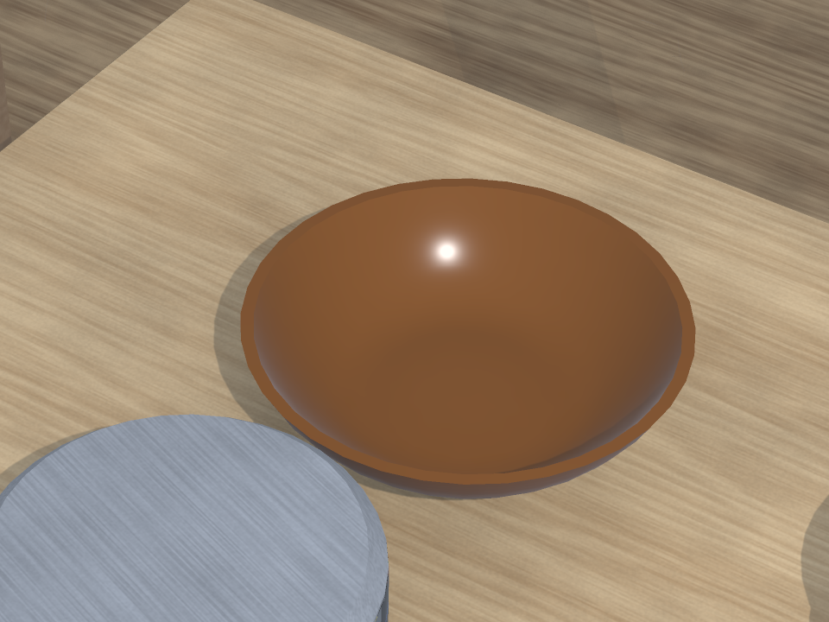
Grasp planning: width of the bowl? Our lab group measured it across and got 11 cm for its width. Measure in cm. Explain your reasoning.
Real size = 11.0 cm (your figure)
No estimate is needed, so the answer is 11.0 cm.
